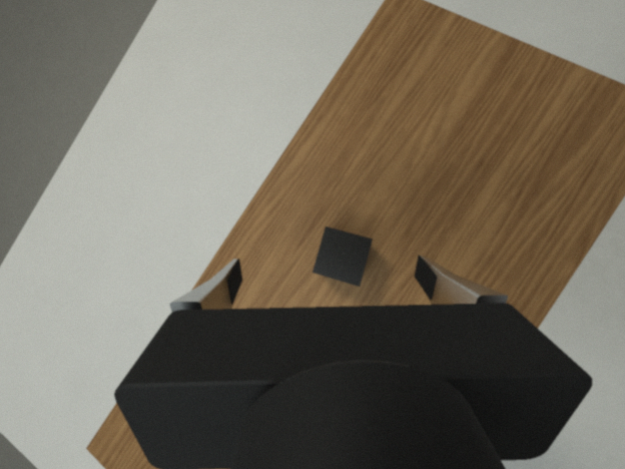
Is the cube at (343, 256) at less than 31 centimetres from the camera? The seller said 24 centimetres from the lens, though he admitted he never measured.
Yep
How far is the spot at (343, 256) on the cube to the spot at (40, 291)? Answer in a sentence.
Going straight from the spot at (343, 256) on the cube to the spot at (40, 291) covers 41 centimetres.
